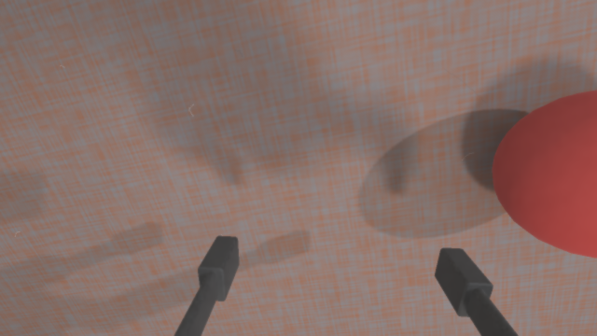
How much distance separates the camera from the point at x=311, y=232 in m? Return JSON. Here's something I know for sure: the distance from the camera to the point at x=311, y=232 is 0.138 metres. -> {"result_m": 0.138}
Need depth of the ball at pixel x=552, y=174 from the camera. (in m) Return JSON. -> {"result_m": 0.079}
